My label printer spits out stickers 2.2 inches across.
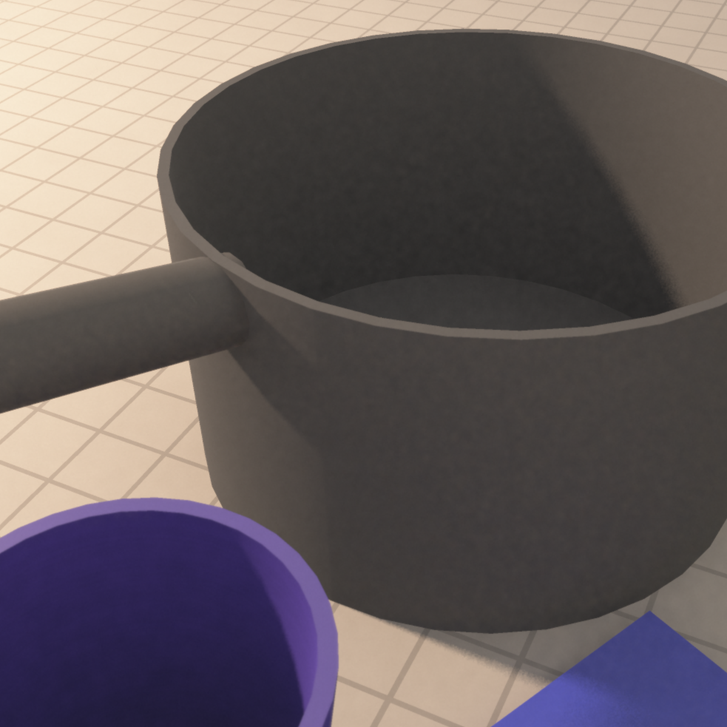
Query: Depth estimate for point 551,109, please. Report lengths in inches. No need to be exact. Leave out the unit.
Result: 14
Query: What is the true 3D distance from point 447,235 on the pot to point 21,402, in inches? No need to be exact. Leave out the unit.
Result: 8
